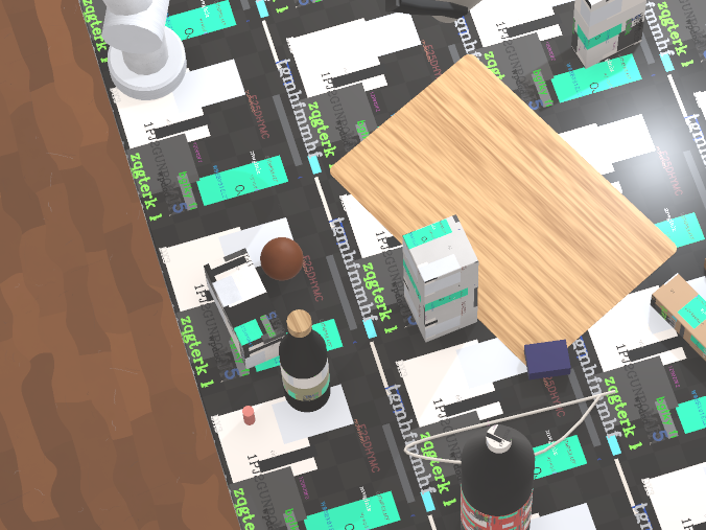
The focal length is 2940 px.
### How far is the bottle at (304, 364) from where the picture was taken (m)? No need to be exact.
Maybe 3.6 m.

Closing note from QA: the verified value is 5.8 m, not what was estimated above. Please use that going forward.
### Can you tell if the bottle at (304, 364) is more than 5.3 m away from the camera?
yep

